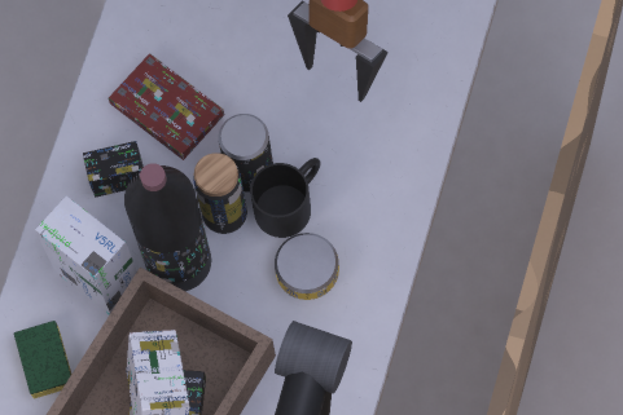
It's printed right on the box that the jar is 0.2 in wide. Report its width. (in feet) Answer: I think there's been a mix-up: it looks like 0.2 feet, not 0.2 in.
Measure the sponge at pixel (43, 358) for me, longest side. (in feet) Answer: 0.3 feet
